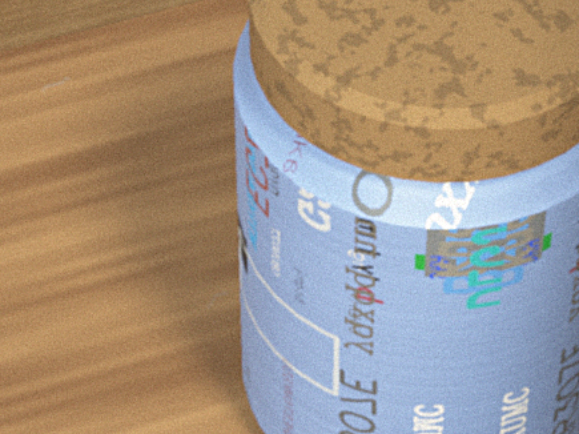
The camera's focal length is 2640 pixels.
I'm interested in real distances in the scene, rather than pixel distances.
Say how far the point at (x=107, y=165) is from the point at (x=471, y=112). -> 5.3 inches
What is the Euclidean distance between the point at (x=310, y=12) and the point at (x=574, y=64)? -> 1.5 inches
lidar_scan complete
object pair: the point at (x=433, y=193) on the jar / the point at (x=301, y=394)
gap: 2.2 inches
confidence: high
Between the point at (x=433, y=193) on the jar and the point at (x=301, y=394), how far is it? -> 2.2 inches
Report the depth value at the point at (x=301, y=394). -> 16.2 inches
